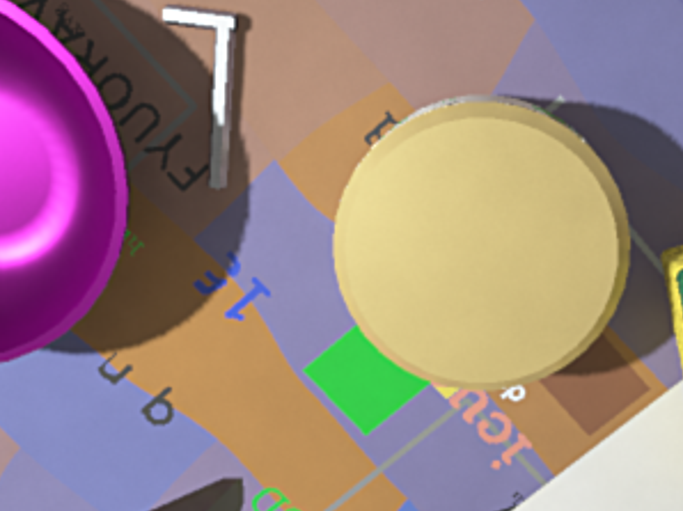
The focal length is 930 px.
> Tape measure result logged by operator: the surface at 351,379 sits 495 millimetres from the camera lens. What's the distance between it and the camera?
495 millimetres
